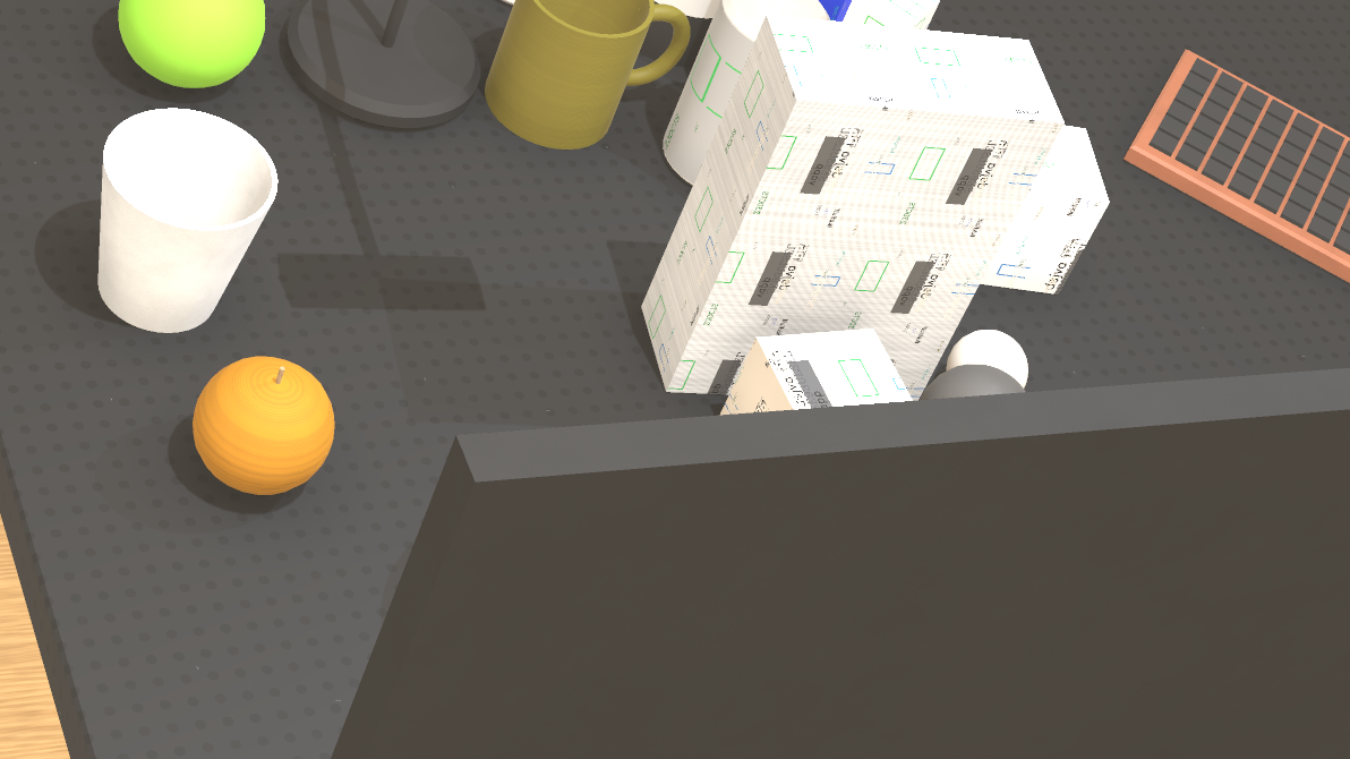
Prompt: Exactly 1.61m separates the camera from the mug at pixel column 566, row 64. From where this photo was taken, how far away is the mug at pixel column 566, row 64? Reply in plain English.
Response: 1.61m.

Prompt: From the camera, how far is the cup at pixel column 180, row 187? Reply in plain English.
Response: 1.48m from the camera.

